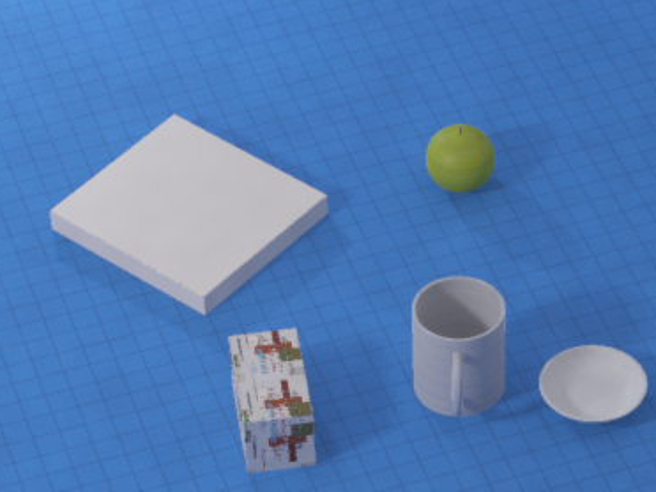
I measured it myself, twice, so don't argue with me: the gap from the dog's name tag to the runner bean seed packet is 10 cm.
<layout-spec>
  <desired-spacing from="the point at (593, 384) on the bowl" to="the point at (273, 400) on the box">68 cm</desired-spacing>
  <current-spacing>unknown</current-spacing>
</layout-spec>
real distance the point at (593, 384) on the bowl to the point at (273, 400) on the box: 33 cm
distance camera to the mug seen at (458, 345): 335 cm
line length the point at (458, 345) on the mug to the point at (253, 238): 32 cm
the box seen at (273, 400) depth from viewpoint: 334 cm
